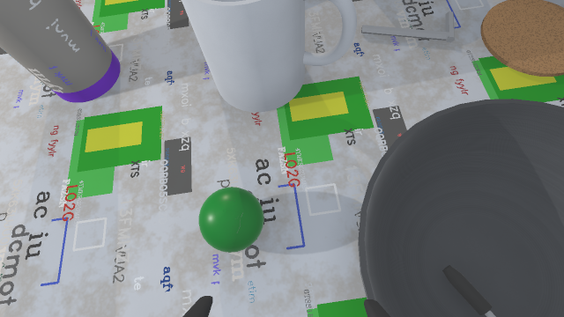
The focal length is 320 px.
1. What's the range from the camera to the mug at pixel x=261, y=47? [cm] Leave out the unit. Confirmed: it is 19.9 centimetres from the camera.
19.9
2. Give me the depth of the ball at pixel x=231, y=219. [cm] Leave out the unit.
18.7
